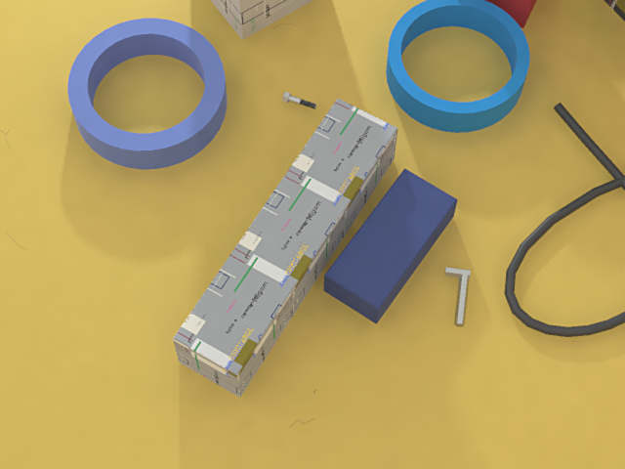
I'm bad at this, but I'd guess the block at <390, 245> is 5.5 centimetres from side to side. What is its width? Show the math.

Distance from the camera: about 75.8 cm
Edge pixels: (362, 225), (418, 265)
Apparent size = sqrt((418 - 362)^2 + (265 - 225)^2) = 69 px
Focal length: about 1250 px
True size = distance from the camera * apparent size / focal length = 75.8 * 69 / 1250 = 4.2 cm
